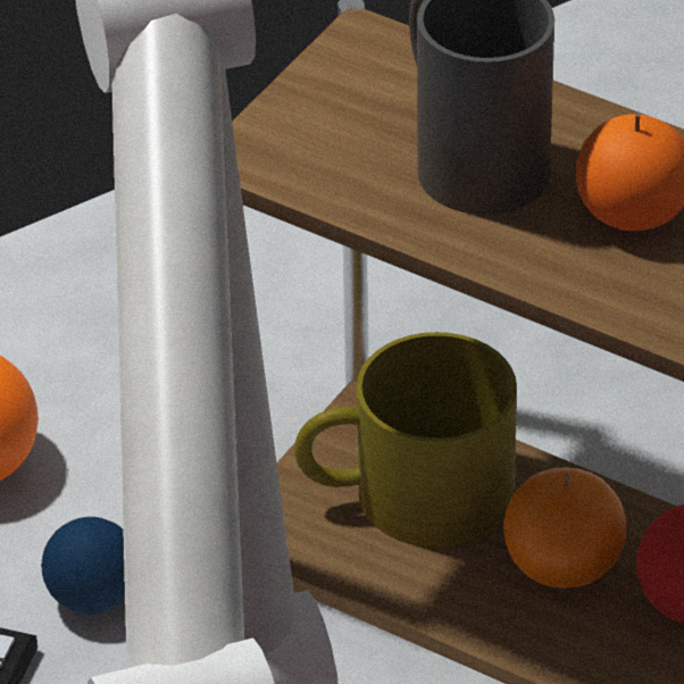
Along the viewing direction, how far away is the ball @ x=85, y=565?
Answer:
Approximately 2.11 m
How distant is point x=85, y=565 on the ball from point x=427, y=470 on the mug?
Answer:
Approximately 0.2 m
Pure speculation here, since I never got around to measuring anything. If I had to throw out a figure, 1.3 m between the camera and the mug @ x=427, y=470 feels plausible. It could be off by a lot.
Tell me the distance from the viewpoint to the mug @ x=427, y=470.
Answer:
Approximately 2.14 m
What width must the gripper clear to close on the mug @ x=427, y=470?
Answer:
Approximately 0.11 m
